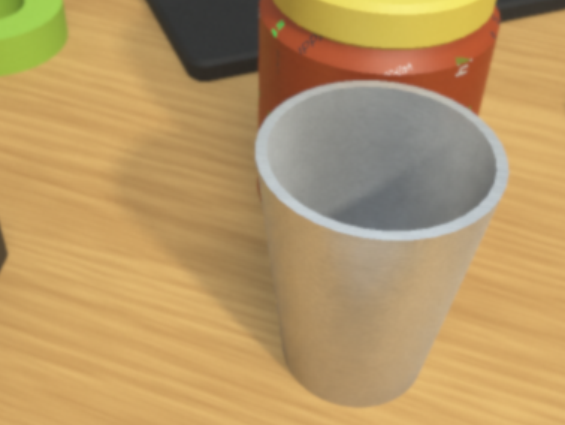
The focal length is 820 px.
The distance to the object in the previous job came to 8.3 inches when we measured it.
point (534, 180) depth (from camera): 13.2 inches
